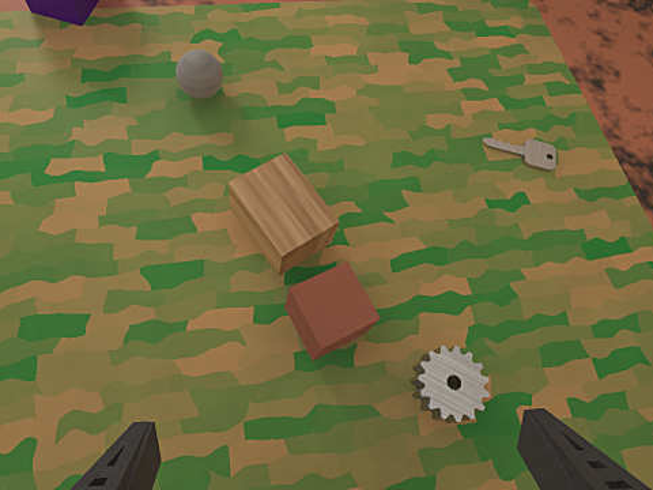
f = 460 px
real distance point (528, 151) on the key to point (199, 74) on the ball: 19.6 cm.
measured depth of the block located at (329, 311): 19.7 cm.
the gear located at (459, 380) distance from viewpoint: 21.4 cm.
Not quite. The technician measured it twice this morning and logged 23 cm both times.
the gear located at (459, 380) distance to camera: 23 cm.
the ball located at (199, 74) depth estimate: 26.4 cm.
